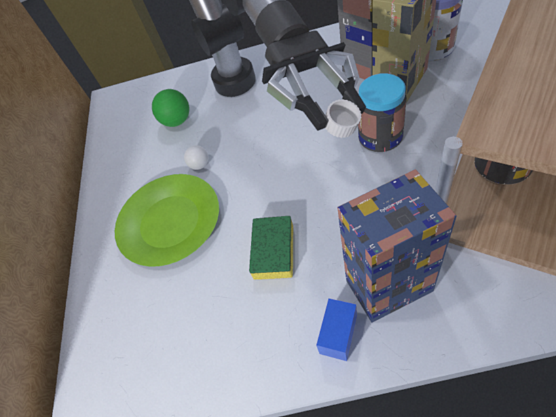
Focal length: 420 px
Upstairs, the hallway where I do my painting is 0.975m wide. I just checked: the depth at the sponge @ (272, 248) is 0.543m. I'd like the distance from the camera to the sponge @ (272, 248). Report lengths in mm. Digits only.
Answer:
543
